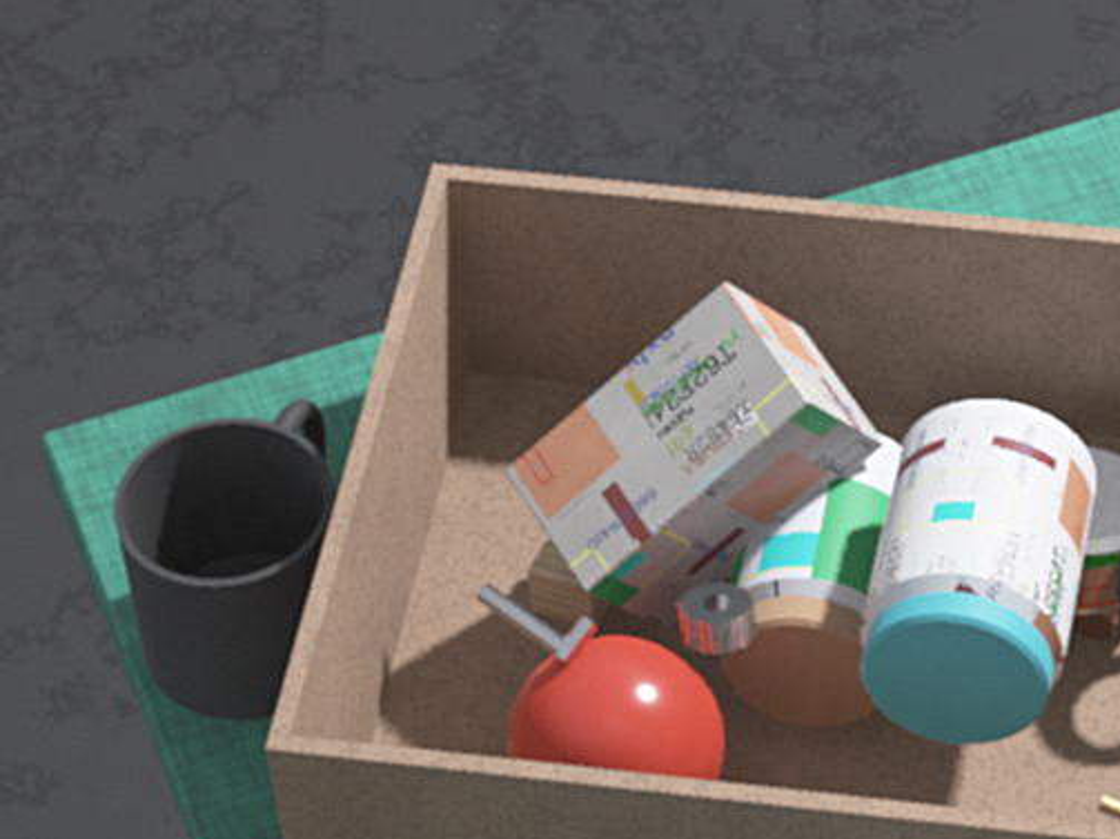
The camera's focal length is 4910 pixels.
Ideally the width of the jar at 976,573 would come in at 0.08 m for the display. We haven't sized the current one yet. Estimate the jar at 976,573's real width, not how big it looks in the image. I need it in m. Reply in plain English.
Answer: It measures about 0.07 m.
